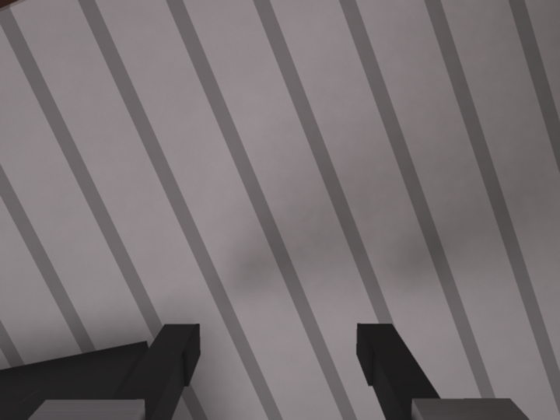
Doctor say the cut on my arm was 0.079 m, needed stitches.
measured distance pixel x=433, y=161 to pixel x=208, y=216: 0.089 m.
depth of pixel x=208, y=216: 0.162 m.
